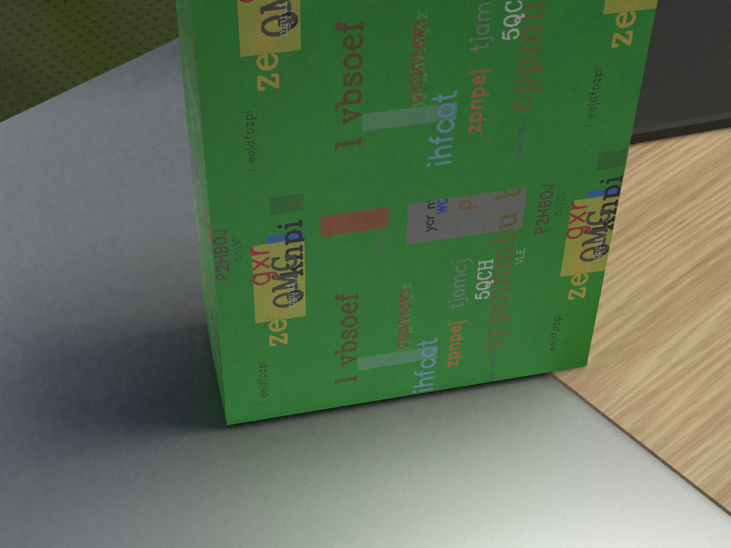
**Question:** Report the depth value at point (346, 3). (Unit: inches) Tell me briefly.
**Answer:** Seen from the camera, point (346, 3) lies at a depth of 16.7 in.

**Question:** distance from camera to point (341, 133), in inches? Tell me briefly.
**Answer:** Relative to the camera, point (341, 133) sits at a depth of 18.1 in.

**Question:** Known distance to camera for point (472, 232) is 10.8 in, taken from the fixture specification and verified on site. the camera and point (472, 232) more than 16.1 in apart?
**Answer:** No.

